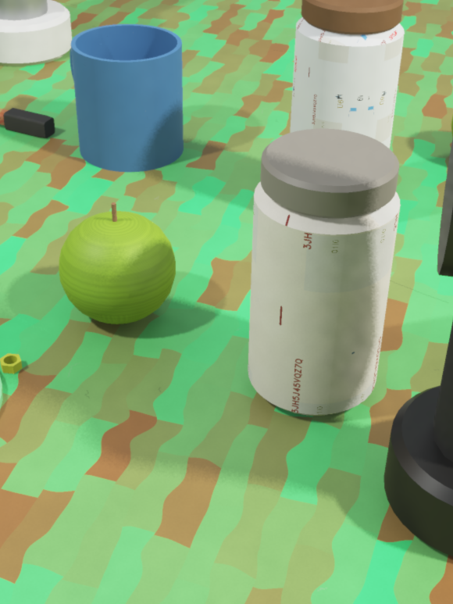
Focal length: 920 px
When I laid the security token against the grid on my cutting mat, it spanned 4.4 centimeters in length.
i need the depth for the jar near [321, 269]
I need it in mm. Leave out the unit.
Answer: 388
